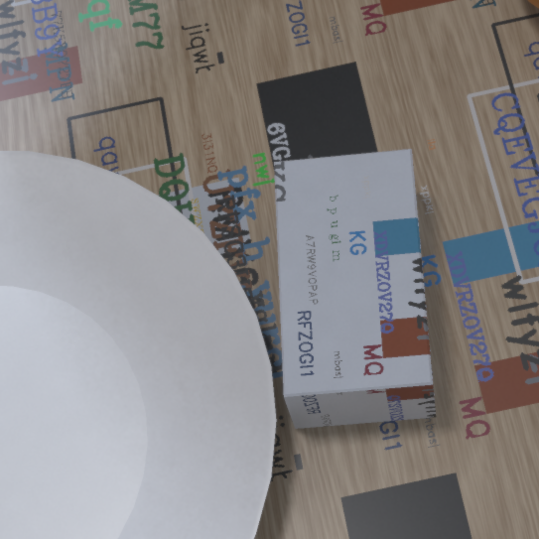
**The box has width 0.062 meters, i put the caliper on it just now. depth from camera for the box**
0.637 meters

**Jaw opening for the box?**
0.062 meters

